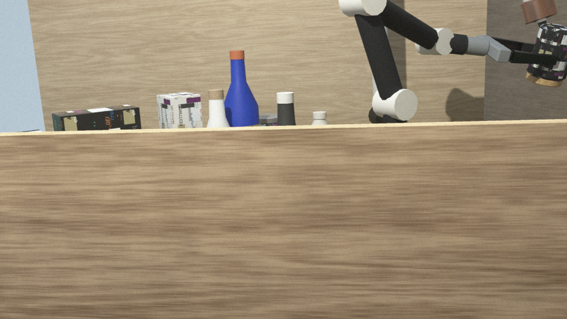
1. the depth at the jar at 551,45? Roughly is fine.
About 131 cm.
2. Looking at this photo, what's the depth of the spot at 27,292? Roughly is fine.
About 67 cm.
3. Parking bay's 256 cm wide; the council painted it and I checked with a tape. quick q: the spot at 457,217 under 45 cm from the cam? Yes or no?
No.
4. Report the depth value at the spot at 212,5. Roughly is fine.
About 163 cm.
